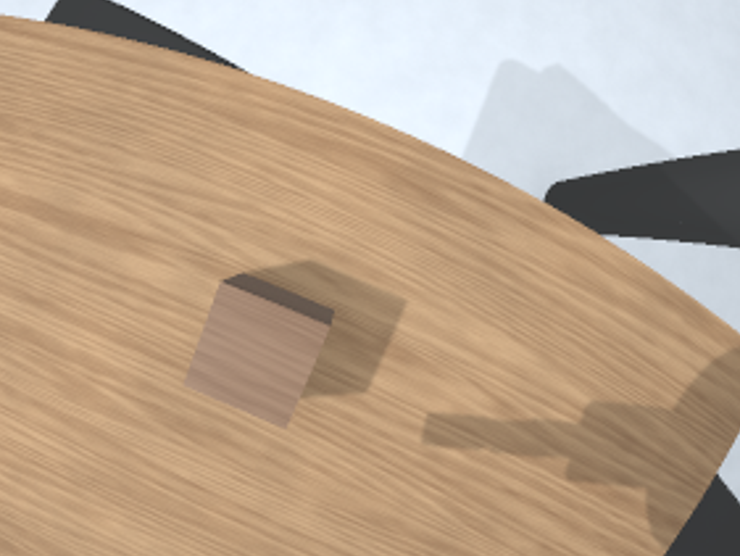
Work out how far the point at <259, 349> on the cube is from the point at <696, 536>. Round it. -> 21 centimetres
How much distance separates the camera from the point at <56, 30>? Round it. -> 20 centimetres
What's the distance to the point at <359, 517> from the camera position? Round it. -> 22 centimetres
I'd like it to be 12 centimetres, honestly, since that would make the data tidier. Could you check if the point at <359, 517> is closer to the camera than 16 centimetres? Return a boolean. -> false
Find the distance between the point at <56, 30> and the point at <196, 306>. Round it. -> 13 centimetres
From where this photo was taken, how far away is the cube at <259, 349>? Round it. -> 17 centimetres
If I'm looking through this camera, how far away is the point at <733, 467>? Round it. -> 104 centimetres
